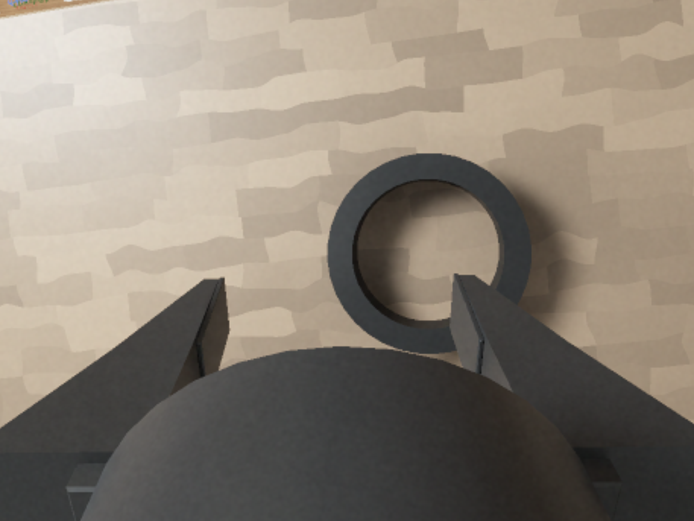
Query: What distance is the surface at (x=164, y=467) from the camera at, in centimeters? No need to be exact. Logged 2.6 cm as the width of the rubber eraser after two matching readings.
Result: It's roughly 7 cm from the lens.
